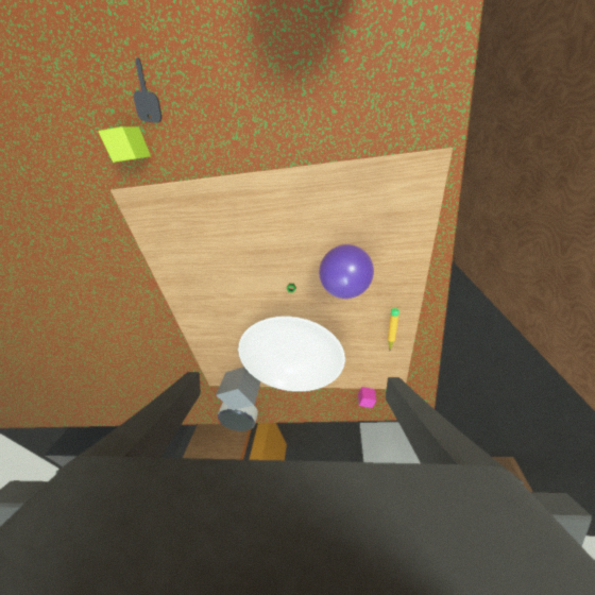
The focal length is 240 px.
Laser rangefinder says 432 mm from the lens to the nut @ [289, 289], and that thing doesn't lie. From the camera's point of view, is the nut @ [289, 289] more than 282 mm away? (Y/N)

Y

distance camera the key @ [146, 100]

302 mm from the camera.

